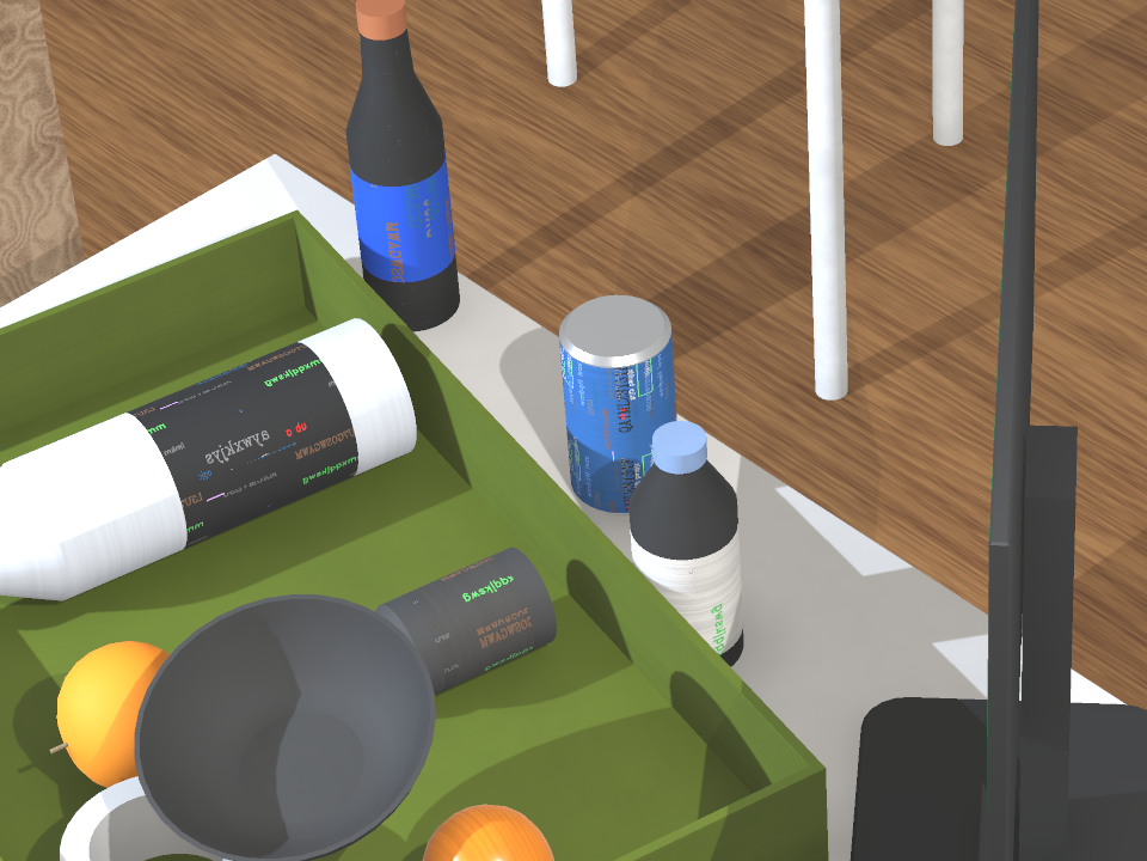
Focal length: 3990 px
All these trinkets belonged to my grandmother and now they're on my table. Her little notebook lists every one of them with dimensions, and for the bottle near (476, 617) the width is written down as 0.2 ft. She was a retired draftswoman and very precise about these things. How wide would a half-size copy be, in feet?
That comes to 0.1 ft.
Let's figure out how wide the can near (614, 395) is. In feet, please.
0.2 ft wide.
